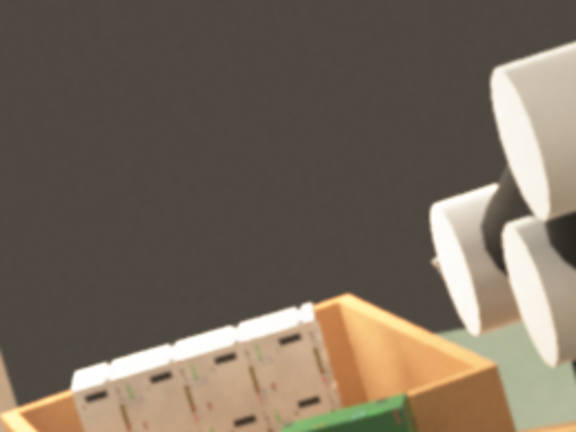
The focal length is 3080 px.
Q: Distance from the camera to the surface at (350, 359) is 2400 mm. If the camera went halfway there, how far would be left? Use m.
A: 1.2 m
